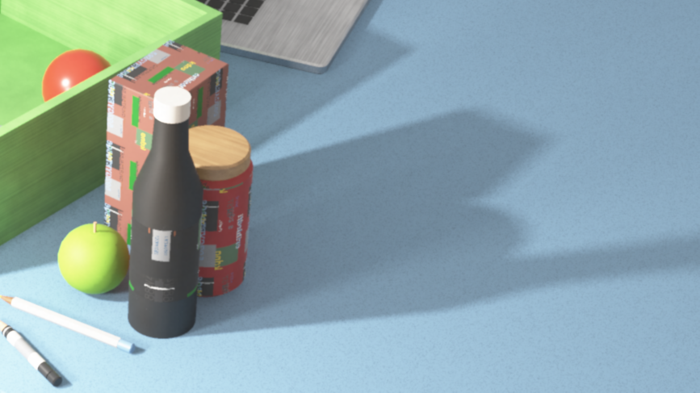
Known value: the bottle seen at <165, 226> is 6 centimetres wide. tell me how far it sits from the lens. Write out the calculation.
Actual size = 6.0 cm (given)
Edge pixels: (131, 211), (201, 214)
Size in the image = sqrt((201 - 131)^2 + (214 - 211)^2) = 70 px
Focal length ≈ 2350 px
Depth = focal length * actual size / size in the image = 2350 * 6.0 / 70 = 201.4 cm
